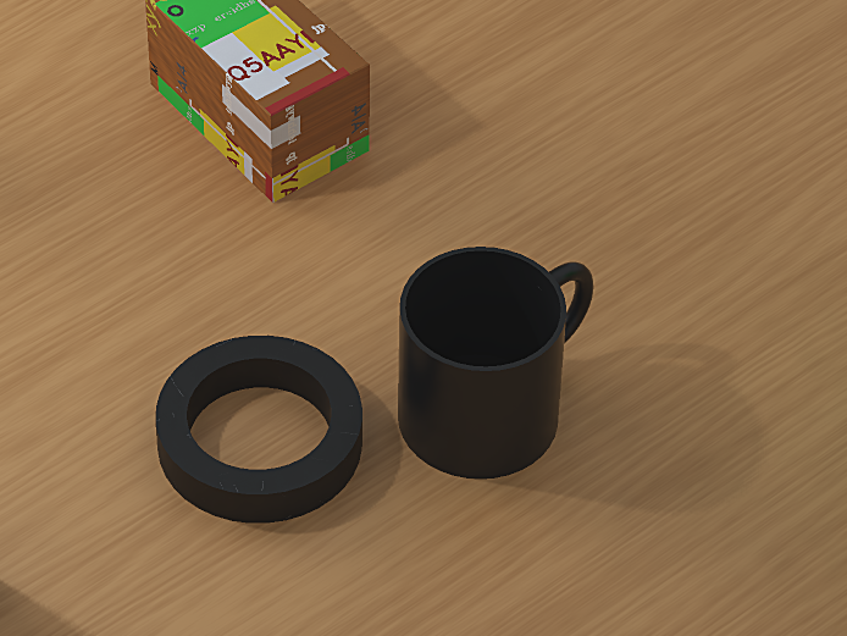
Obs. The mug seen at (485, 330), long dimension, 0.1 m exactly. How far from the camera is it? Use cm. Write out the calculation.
True span = 10.0 cm (given)
Edge pixels: (464, 476), (505, 249)
Apparent span = √((505 − 464)² + (476 − 249)²) = 231 px
Focal length ≈ 3100 px
Distance = focal length × true span ÷ apparent span = 3100 × 10.0 ÷ 231 = 134.2 cm
